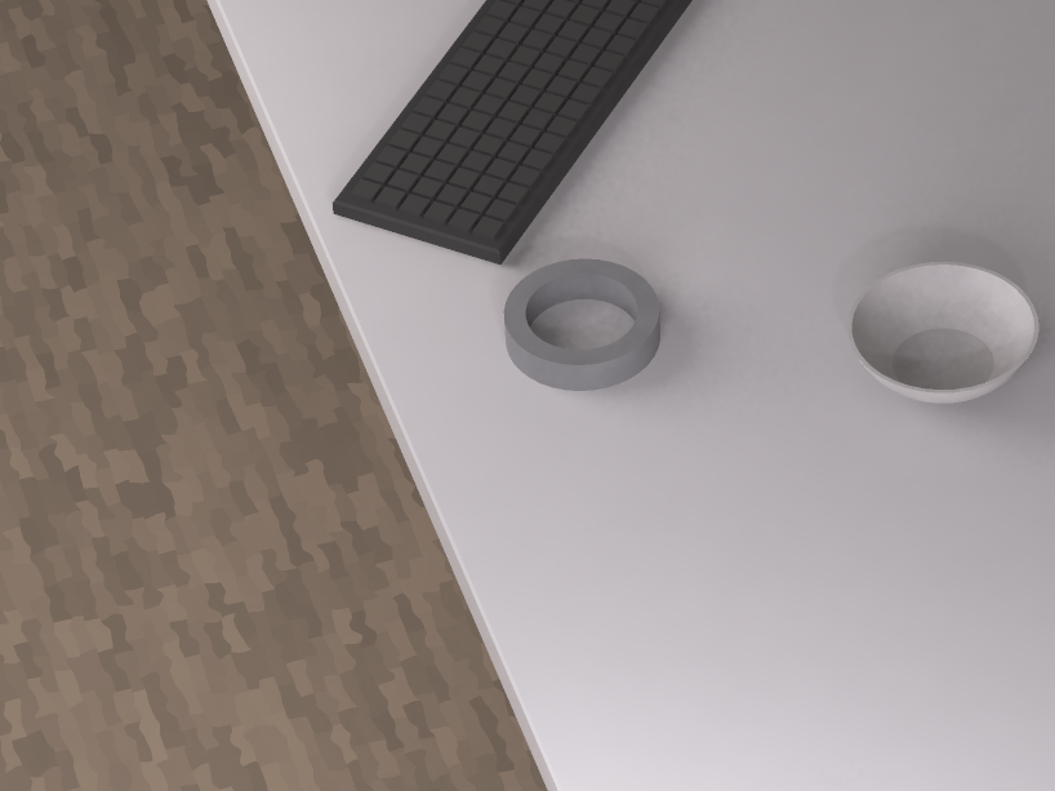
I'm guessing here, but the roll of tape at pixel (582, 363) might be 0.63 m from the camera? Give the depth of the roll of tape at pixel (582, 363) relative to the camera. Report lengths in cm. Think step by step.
Actual size ≈ 10.5 cm
Edges: (504, 324), (659, 324)
Size in the image = 659 − 504 = 155 px
Focal length ≈ 6540 px
Depth = focal length × actual size ÷ size in the image = 6540 × 10.5 ÷ 155 = 443.0 cm
